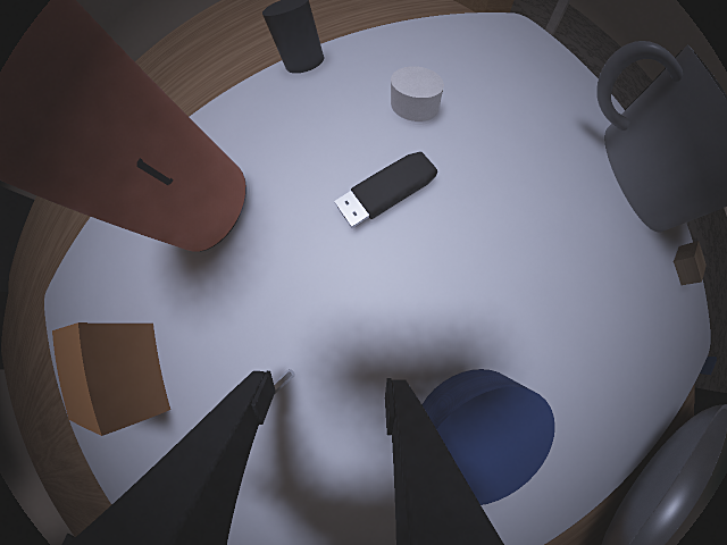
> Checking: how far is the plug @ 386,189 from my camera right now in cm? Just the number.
10.4
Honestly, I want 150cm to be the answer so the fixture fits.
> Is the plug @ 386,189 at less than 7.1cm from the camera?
no
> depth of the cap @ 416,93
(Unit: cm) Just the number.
10
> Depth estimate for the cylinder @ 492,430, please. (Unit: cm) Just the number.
6.9
